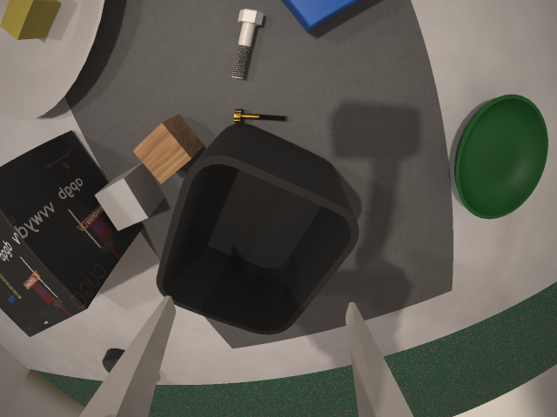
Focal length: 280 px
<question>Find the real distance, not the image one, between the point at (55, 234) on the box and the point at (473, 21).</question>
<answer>approximately 313 mm</answer>
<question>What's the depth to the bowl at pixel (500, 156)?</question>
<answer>approximately 176 mm</answer>
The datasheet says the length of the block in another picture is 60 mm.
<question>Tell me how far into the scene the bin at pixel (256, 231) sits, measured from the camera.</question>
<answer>approximately 216 mm</answer>
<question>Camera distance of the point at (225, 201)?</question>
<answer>approximately 204 mm</answer>
